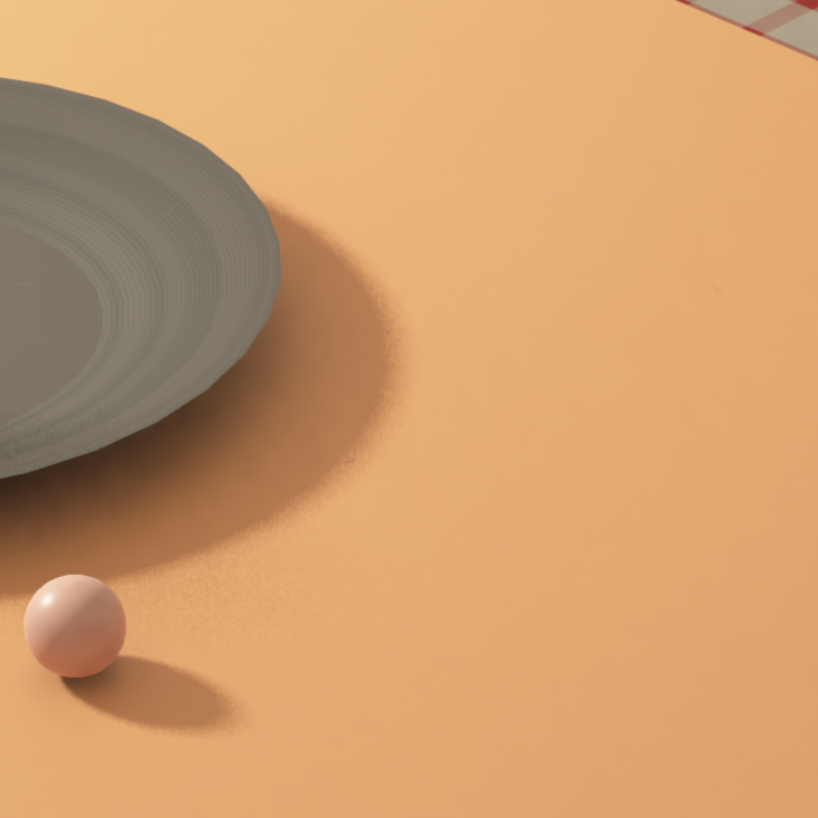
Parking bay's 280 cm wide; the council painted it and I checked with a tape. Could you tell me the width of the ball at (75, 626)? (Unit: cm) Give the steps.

Depth: about 126.3 cm
Endpoints: (25, 626), (125, 626)
Apparent size = 125 - 25 = 100 px
Focal length: about 5010 px
True size = depth * apparent size / focal length = 126.3 * 100 / 5010 = 2.5 cm
